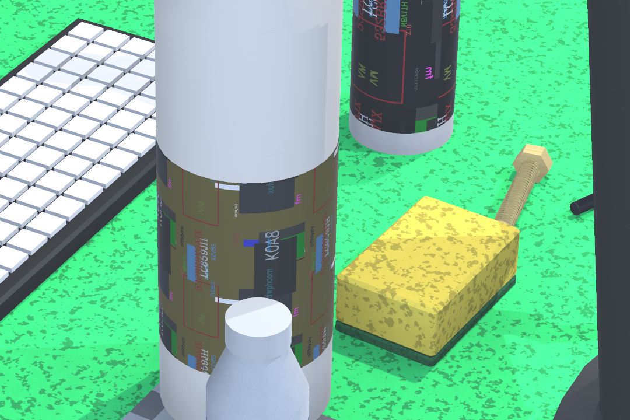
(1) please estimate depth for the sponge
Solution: 1.4m.
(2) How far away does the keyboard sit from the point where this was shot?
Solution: 1.5m.
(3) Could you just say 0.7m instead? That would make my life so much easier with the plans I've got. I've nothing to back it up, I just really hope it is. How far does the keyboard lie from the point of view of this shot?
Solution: 1.5m.
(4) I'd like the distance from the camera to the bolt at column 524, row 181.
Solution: 1.5m.
